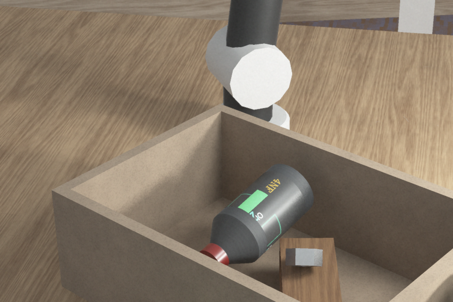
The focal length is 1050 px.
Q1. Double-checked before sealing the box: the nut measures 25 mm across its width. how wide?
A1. 25 mm

